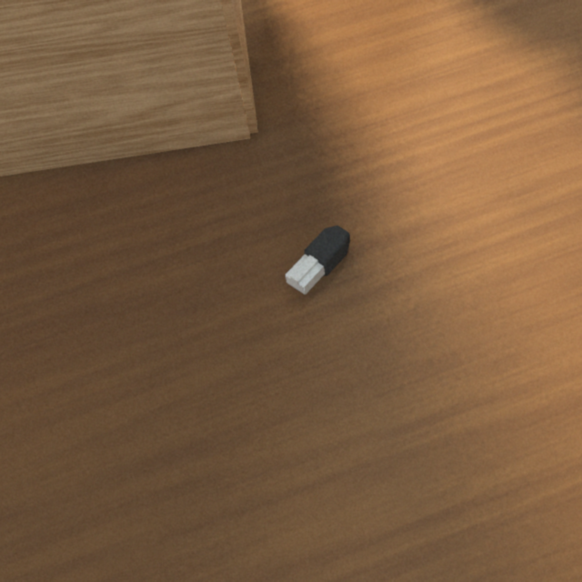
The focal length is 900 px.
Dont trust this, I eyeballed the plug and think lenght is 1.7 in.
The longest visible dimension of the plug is 1.5 in.
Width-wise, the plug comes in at 0.6 in.
